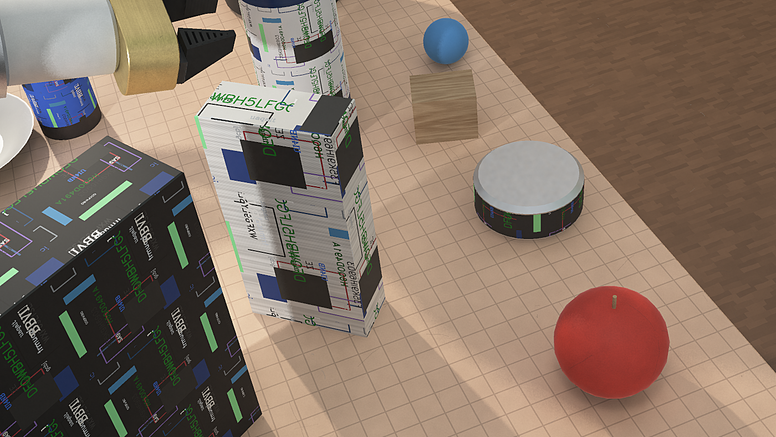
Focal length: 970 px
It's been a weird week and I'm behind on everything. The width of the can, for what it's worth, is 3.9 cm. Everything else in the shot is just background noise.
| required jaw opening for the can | 3.9 cm |
